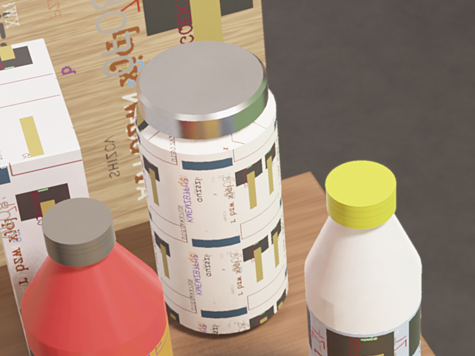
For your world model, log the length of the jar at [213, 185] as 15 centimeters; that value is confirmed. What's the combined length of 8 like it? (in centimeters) 120cm
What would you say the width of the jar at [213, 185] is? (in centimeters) around 6.5cm
